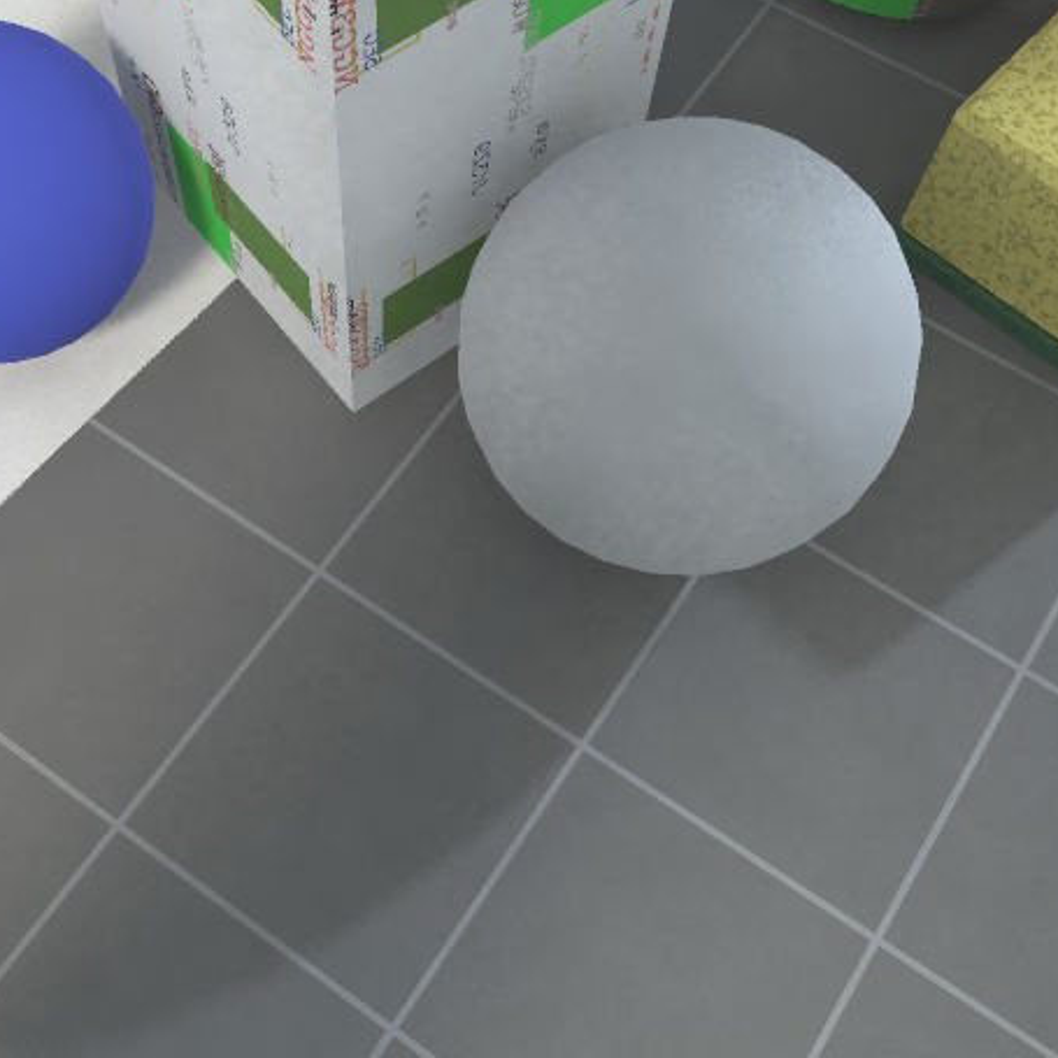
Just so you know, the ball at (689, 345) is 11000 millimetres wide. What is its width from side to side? That 11000 millimetres doesn't fit this picture. I'd estimate 65 millimetres.
